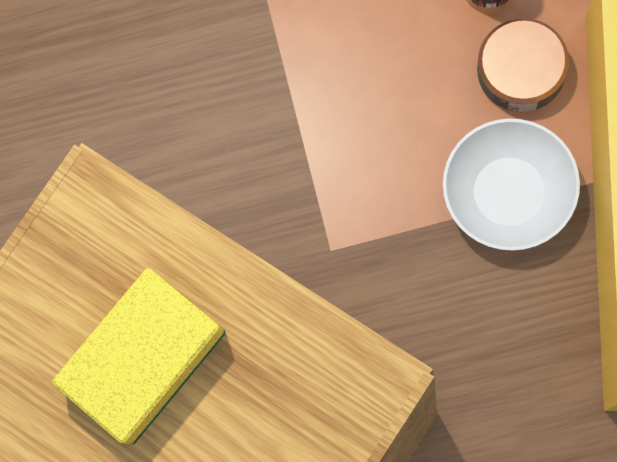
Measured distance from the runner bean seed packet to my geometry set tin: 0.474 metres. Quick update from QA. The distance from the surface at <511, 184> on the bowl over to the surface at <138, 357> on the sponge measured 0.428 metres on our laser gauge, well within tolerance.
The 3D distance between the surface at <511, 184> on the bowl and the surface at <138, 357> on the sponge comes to 0.428 metres.
